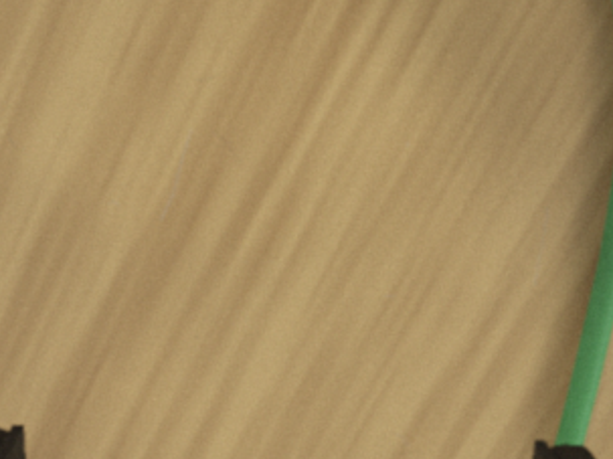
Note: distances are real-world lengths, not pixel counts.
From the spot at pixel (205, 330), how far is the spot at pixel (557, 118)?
Looks like 3.9 inches.
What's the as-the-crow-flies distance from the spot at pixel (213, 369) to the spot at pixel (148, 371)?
About 0.7 inches apart.
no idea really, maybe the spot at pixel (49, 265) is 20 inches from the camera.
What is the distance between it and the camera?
I'd estimate 8.4 inches.
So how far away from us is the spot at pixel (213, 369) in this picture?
8.8 inches or so.
